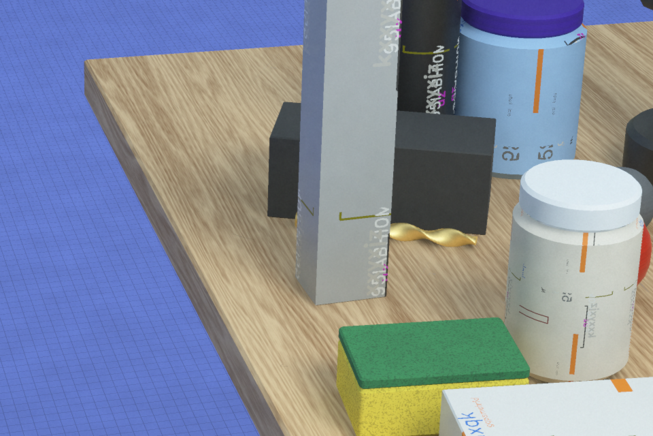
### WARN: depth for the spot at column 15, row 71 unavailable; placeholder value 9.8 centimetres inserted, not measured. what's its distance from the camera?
About 334.4 centimetres.

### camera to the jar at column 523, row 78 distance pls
Maybe 123.7 centimetres.

